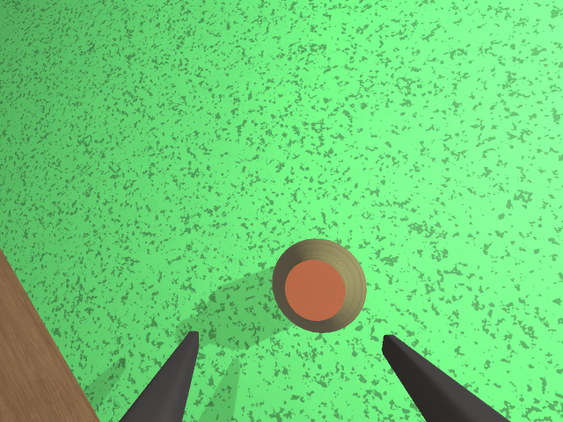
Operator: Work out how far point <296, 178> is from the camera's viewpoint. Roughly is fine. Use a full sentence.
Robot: Point <296, 178> is at a depth of 15 in.
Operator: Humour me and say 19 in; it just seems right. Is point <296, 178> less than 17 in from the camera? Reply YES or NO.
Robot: YES
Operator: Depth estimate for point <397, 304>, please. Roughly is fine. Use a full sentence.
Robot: Seen from the camera, point <397, 304> lies at a depth of 13 in.
